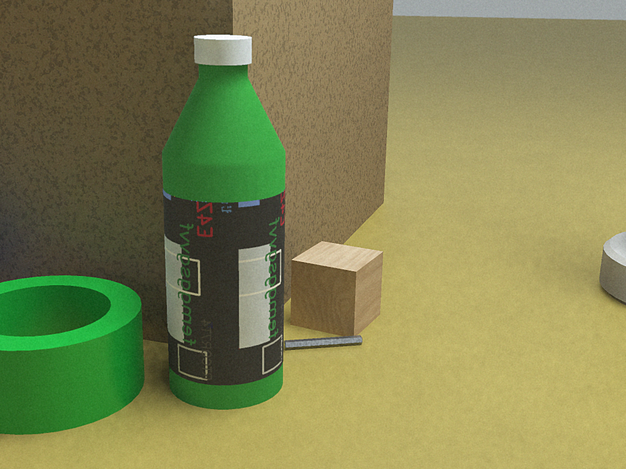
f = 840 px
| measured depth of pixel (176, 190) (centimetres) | 43.9 |
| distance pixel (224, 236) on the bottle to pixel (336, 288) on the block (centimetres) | 14 |
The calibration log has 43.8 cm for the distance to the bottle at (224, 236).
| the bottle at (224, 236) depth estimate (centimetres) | 43.8 |
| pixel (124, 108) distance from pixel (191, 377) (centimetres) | 16.9 |
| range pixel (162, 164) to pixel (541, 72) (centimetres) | 188.5 |
